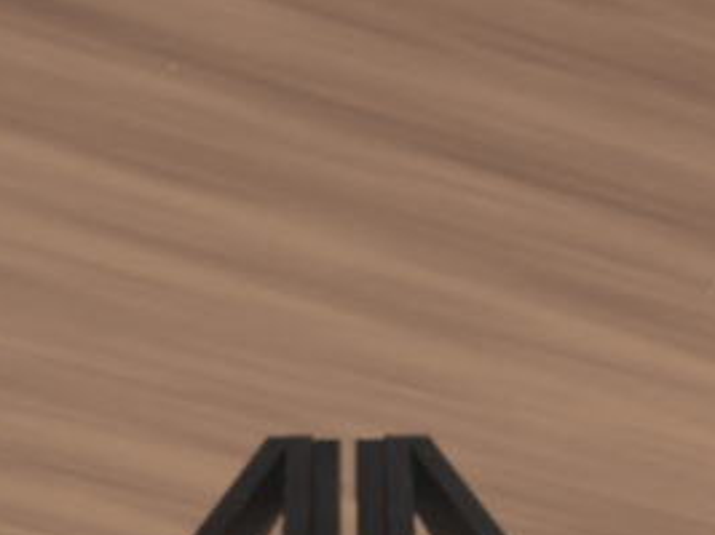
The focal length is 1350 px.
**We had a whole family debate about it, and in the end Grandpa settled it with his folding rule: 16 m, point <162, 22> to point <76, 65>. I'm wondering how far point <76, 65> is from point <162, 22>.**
It looks closer to 16 mm, so I'd double-check that 16 m.

